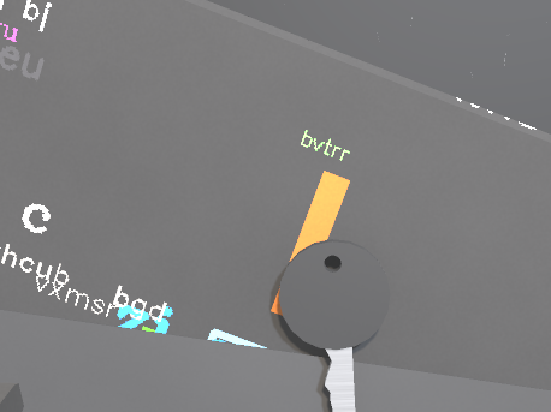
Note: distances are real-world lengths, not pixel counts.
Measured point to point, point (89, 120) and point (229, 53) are 3.6 cm apart.
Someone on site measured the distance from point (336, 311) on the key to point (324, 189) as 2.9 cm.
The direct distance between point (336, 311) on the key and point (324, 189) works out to 2.9 cm.
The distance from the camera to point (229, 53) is 14.4 cm.
